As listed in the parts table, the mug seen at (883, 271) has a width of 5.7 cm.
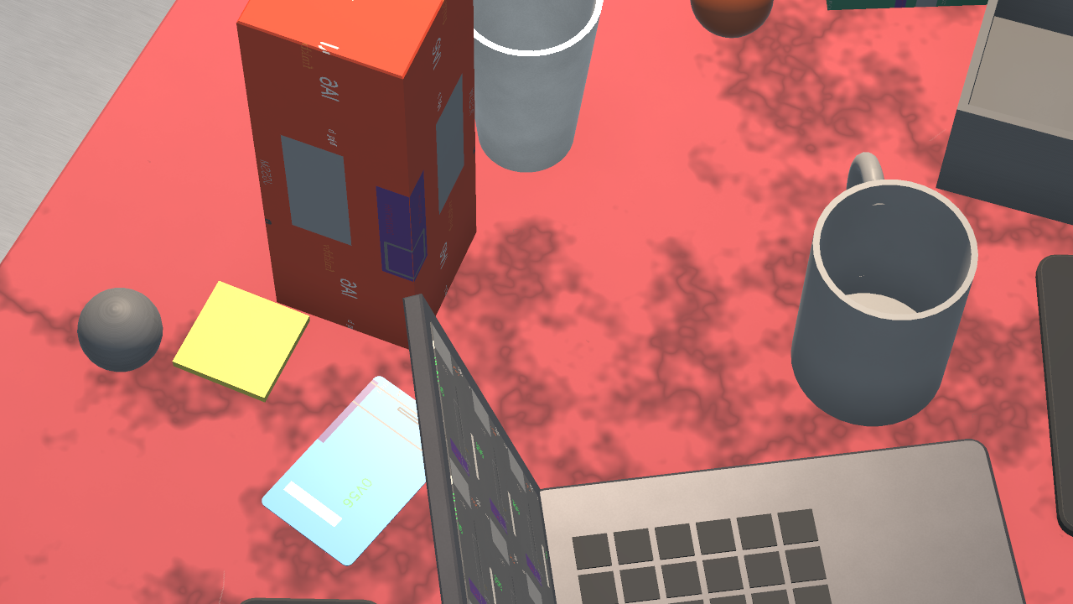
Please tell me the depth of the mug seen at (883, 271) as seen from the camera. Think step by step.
True span ~ 5.7 cm (as stated)
Edges: (807, 271), (960, 319)
Span in pixels = sqrt((960 - 807)**2 + (319 - 271)**2) = 160 px
Focal length ~ 2600 px
Distance = focal length * true span / span in pixels = 2600 * 5.7 / 160 = 92.6 cm
